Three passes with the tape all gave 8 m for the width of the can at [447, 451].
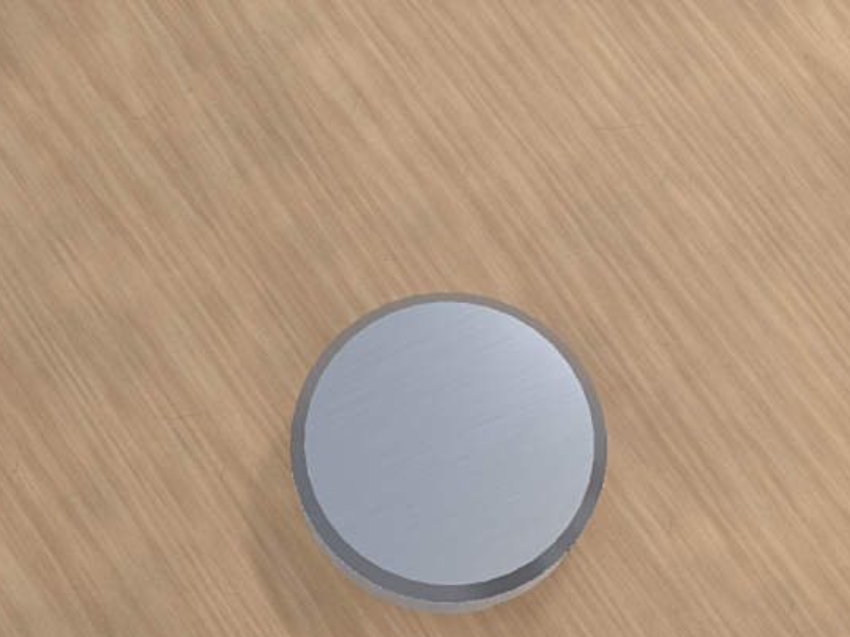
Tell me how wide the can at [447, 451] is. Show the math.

8 m can't be right, so I'll go by the picture.
Distance: about 44.7 cm
Edges: (290, 452), (606, 452)
Size in pixels = 606 - 290 = 316 px
Focal length: about 1680 px
Physical size = distance * size in pixels / focal length = 44.7 * 316 / 1680 = 8.4 cm
